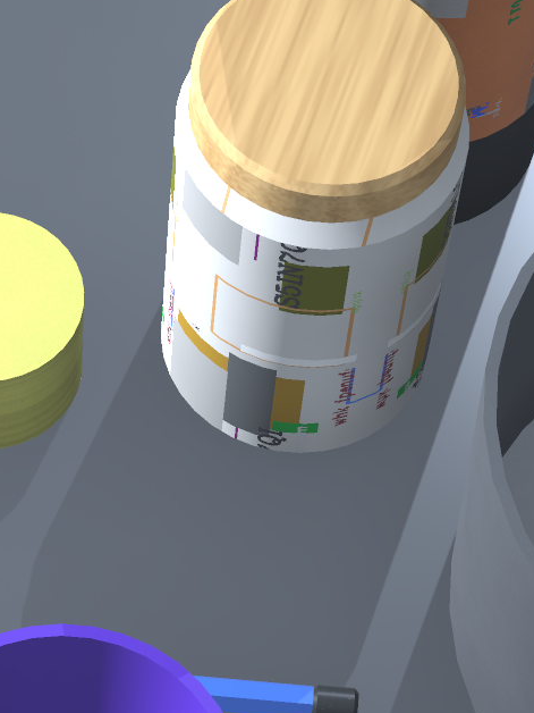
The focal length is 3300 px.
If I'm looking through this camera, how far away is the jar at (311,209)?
765 millimetres
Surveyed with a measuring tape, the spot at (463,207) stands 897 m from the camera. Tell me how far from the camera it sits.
897 m can't be right. It looks like about 897 millimetres.
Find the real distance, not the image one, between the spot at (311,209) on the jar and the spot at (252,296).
41 millimetres
